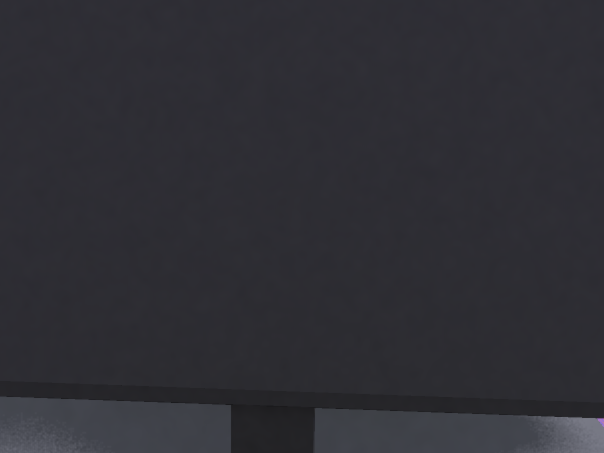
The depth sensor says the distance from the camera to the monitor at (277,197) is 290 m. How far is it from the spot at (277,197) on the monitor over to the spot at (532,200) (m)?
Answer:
0.161 m
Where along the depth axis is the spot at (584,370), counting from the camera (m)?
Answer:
1.152 m
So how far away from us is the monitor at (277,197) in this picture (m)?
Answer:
290 m can't be right. It looks like about 1.126 m.
